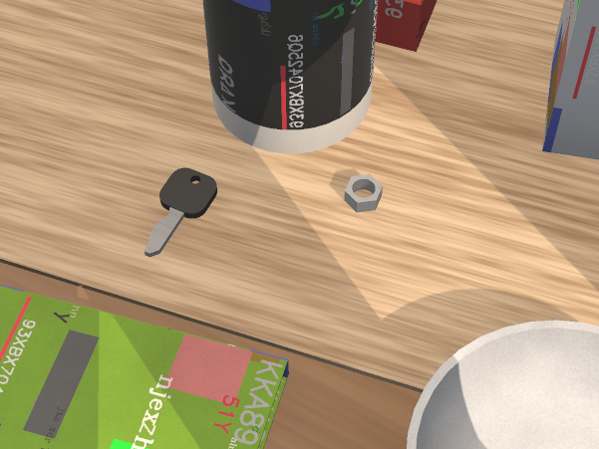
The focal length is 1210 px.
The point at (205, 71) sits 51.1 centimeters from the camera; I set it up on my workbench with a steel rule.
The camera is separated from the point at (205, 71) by 51.1 centimeters.
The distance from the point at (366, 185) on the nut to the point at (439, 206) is 2.9 centimeters.
